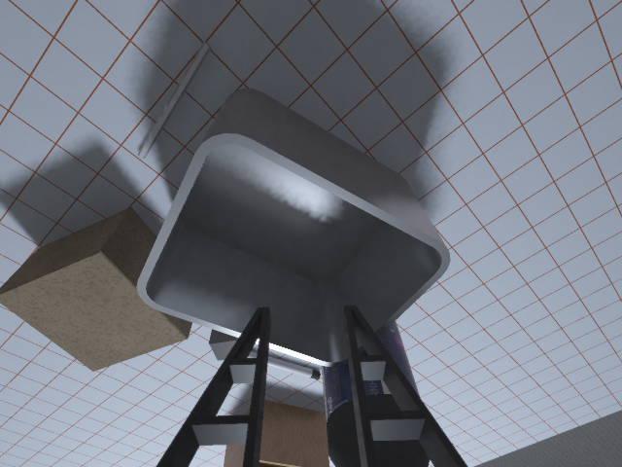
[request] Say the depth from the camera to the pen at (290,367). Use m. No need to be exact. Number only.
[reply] 0.36
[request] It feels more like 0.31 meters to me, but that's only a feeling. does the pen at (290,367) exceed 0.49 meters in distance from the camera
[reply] no
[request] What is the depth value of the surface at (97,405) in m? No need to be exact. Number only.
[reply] 0.39
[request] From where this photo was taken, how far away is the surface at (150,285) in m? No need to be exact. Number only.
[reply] 0.2
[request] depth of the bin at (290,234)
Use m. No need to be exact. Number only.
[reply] 0.27
